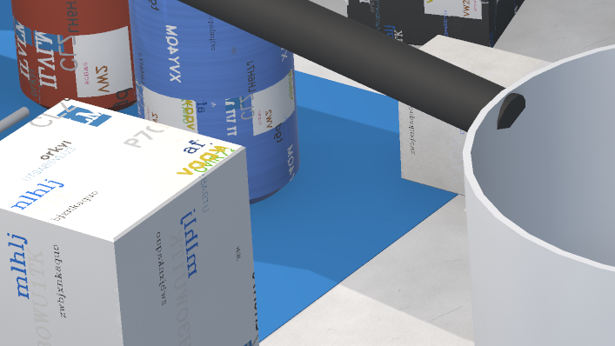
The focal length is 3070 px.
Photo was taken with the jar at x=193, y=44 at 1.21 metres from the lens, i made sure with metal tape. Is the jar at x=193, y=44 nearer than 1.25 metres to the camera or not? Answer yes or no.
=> Yes
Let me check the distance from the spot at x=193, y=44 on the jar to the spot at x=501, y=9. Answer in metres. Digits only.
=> 0.21
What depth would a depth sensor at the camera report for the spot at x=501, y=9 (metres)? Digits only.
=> 1.38
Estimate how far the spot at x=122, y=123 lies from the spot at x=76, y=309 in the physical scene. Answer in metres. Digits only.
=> 0.07
